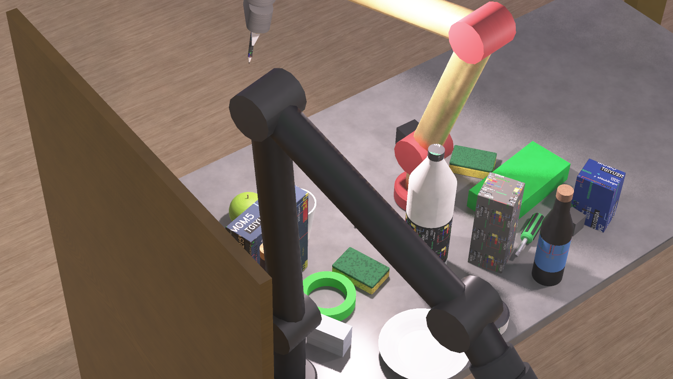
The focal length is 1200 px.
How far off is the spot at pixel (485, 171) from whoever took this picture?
2.52m
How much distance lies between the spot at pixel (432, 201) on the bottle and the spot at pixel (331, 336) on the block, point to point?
0.3m
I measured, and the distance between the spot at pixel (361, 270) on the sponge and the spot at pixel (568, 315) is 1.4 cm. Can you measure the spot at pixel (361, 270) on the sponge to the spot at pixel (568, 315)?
I think there's been a mix-up: it looks like 1.35m, not 1.4 cm.
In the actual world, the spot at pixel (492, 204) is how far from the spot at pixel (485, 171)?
0.29m
